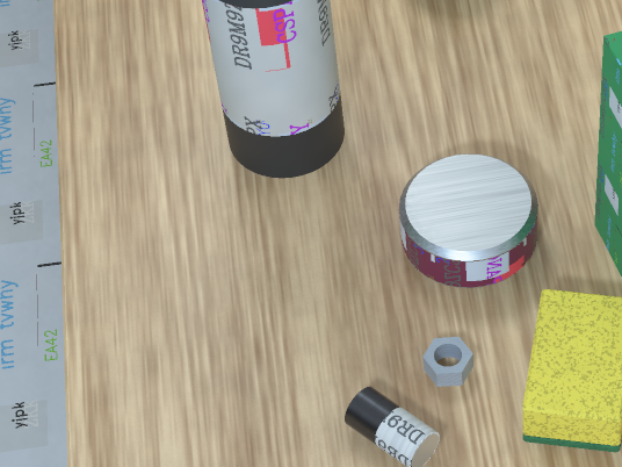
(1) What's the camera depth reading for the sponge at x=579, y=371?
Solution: Around 105.5 cm
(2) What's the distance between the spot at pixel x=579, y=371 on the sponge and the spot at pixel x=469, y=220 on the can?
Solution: Around 12.8 cm
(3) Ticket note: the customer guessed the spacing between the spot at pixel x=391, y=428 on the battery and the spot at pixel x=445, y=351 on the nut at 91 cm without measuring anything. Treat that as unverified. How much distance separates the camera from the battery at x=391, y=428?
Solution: Around 105.4 cm
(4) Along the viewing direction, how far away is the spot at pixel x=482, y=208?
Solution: Around 113.6 cm
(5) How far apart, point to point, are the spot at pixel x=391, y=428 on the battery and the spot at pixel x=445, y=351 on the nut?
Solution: Around 7.4 cm
